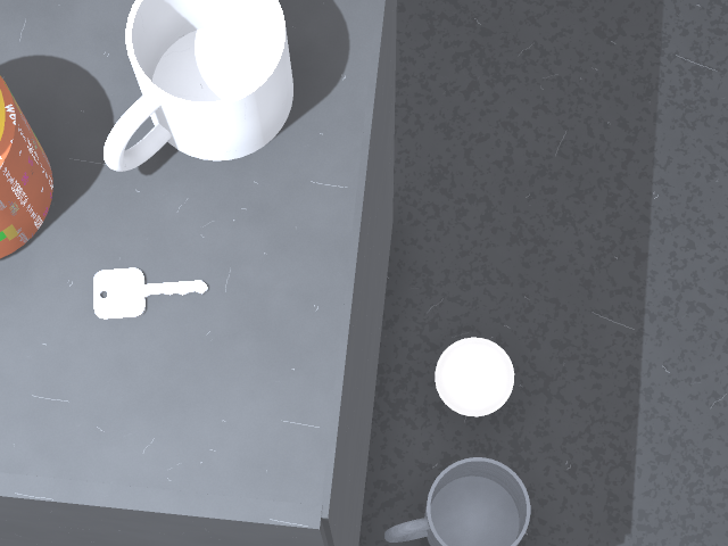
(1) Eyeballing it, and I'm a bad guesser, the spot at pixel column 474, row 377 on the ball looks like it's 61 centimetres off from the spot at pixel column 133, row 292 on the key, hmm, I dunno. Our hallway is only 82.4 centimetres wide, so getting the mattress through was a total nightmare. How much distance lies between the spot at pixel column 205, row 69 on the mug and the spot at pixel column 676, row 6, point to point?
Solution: 79.9 centimetres
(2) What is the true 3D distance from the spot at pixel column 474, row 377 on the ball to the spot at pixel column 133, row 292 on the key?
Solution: 60 centimetres
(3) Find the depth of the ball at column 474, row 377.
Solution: 141.4 centimetres
